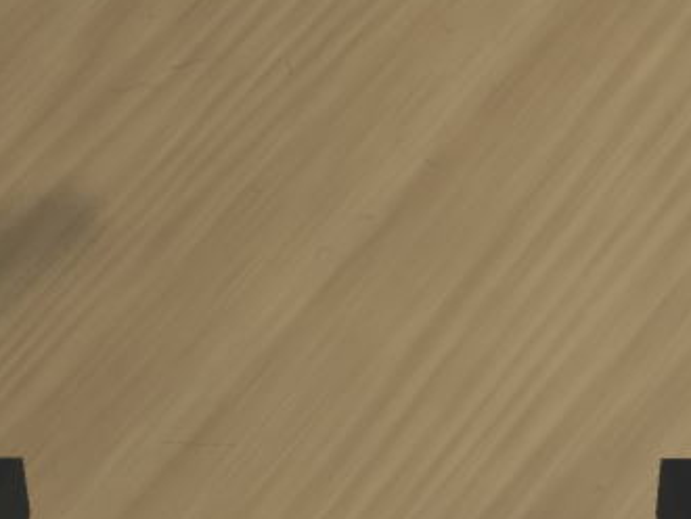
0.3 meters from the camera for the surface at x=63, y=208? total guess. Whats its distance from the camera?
approximately 0.357 meters
